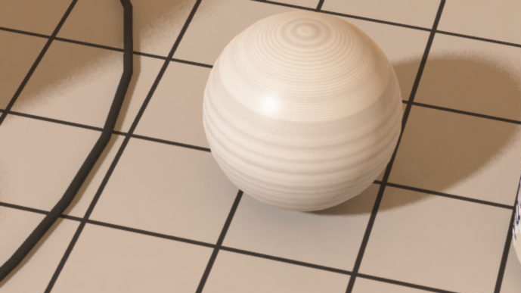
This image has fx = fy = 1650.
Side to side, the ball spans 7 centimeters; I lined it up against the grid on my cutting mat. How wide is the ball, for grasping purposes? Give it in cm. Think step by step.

Physical span = 7.0 cm (given)
Answer: 7.0 cm
